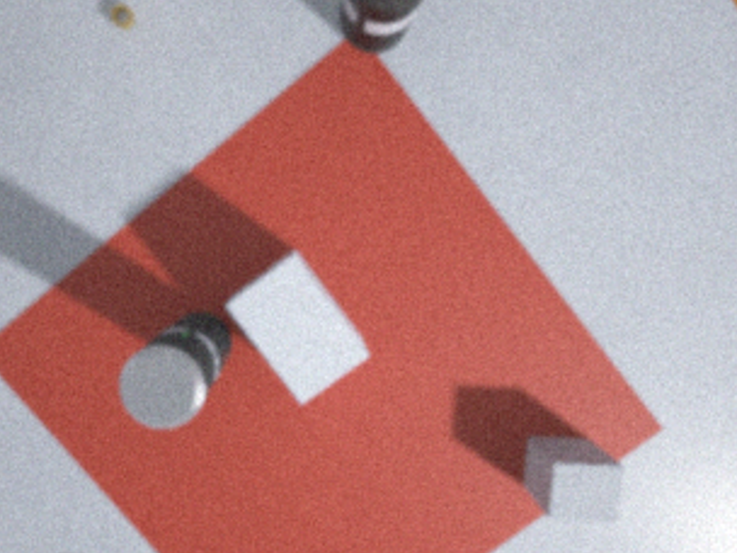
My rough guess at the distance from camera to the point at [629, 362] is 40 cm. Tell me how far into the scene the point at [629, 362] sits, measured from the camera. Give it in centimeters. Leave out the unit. 51
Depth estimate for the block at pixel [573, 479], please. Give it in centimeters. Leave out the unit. 45
